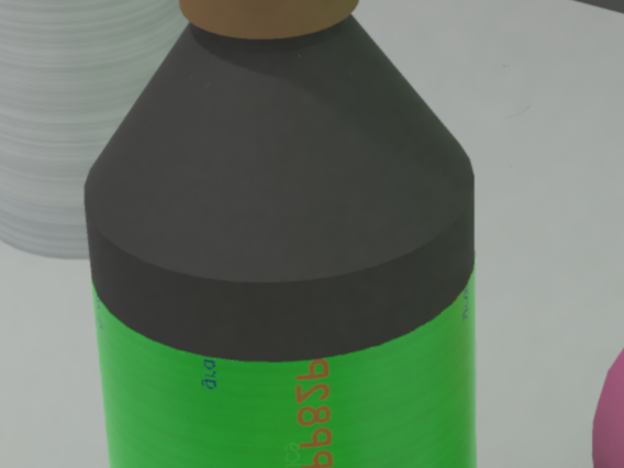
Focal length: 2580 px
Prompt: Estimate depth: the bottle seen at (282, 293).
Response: Estimated at 41.9 cm.

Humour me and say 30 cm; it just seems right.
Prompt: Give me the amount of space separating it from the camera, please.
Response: 41.9 cm, roughly.

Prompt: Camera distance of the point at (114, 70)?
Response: 61.4 cm.

